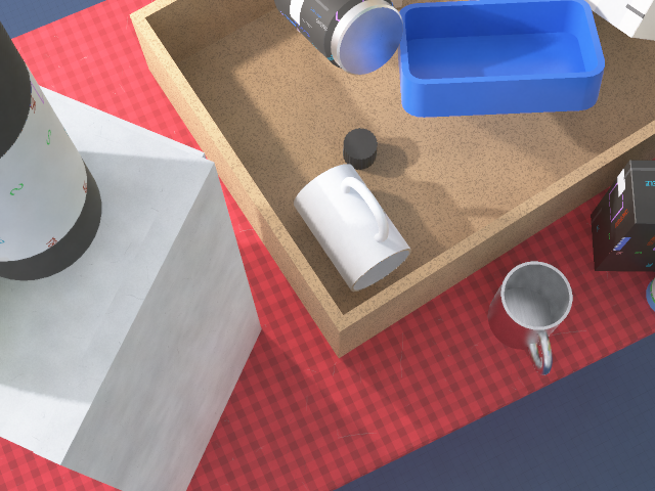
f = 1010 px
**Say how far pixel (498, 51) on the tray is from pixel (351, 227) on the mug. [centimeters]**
24.6 centimetres

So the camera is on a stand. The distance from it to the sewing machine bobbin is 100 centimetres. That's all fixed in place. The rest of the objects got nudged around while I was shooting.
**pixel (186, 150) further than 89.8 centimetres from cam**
no

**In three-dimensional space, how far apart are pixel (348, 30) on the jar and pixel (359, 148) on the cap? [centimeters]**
16.3 centimetres

